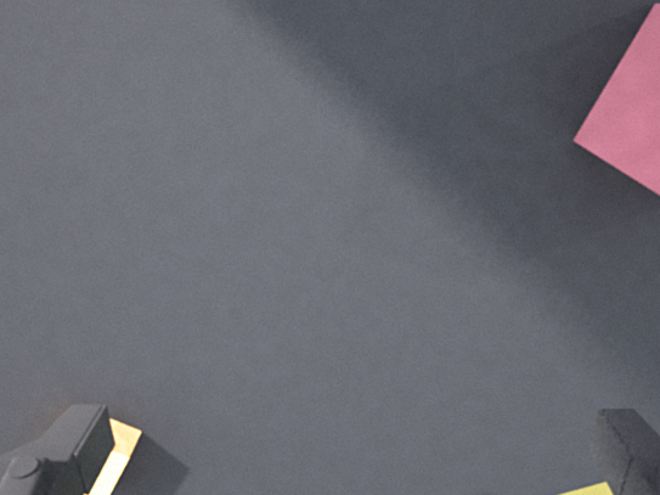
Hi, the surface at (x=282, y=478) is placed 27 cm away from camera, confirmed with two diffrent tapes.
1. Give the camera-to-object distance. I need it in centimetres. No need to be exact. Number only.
27
